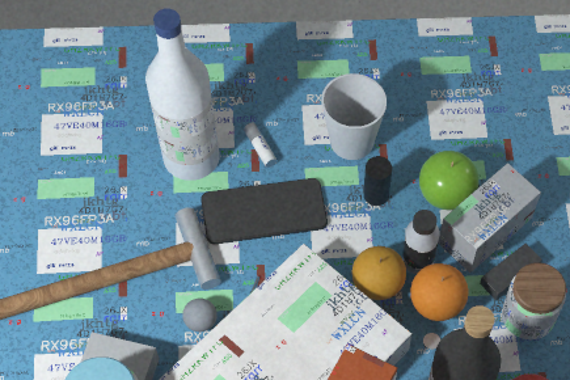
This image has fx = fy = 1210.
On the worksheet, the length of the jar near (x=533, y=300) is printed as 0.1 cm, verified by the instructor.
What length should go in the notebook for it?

0.1 cm can't be right. It looks like about 0.1 meters.

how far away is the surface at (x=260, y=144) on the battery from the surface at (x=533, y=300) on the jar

roughly 0.44 meters

